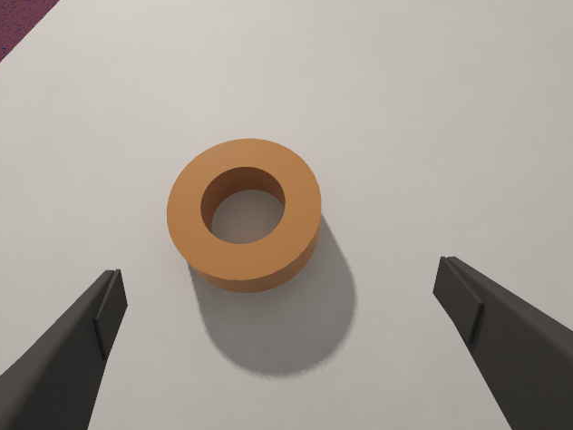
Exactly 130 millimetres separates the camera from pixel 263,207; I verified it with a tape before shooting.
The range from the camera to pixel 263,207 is 130 millimetres.
